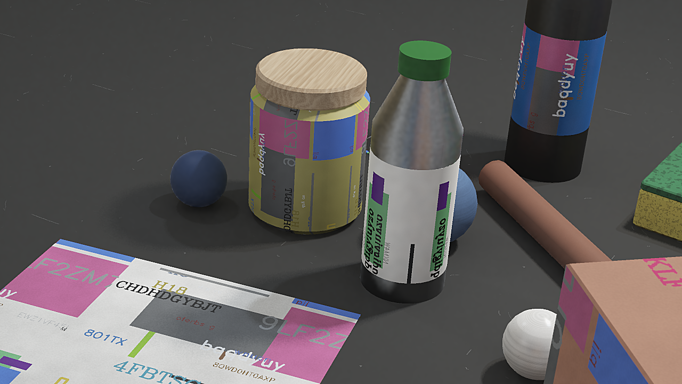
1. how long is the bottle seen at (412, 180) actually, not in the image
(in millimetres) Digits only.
163
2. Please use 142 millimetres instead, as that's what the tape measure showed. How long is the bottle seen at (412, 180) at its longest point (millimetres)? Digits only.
142
